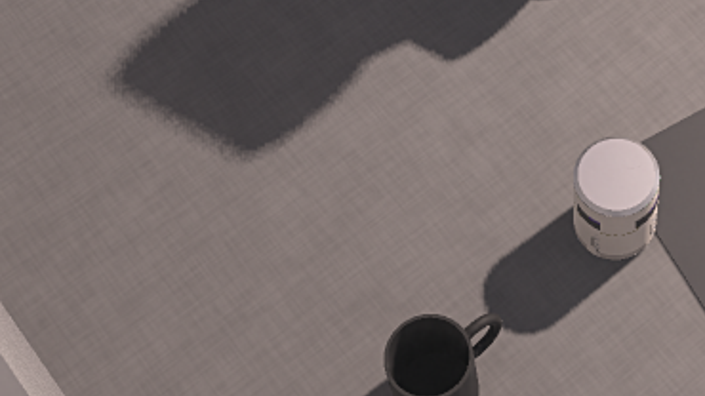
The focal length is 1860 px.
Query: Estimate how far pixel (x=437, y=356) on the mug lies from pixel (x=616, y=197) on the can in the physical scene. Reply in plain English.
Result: Straight line: 0.22 m.
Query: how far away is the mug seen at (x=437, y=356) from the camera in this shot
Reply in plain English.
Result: 1.61 m from the camera.
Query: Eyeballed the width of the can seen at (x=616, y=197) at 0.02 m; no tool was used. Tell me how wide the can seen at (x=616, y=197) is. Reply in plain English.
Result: Something like 0.07 m.
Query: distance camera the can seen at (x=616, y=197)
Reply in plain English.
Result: About 1.57 m.
